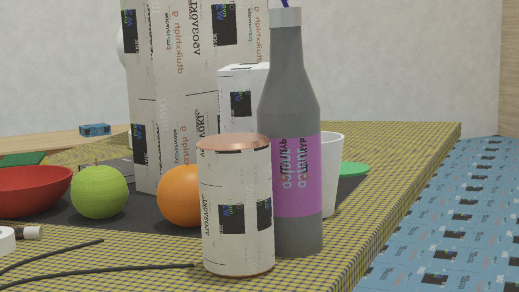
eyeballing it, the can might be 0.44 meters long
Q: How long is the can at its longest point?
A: 0.129 meters
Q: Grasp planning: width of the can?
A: 0.064 meters
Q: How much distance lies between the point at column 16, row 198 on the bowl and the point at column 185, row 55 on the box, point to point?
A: 0.285 meters
